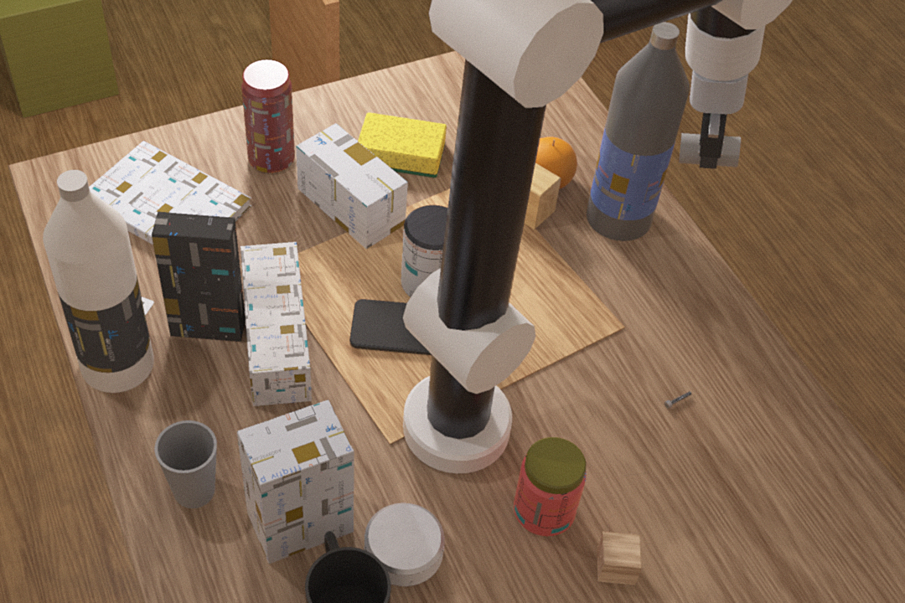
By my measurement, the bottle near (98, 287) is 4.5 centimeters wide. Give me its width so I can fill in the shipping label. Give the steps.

Real size = 4.5 cm (given)
No estimate is needed, so the answer is 4.5 cm.
